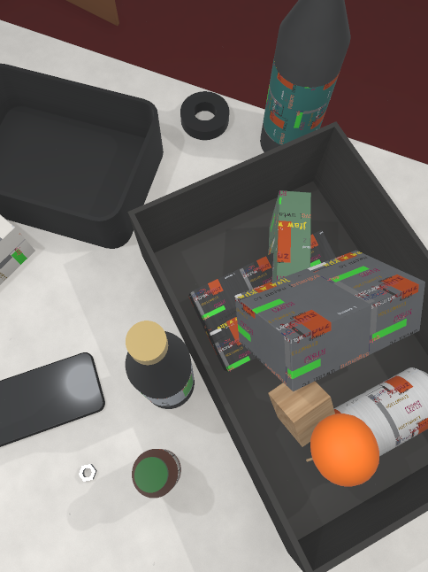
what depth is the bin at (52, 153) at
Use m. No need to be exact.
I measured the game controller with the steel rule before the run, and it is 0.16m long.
0.66m
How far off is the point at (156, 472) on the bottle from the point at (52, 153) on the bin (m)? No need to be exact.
0.46m
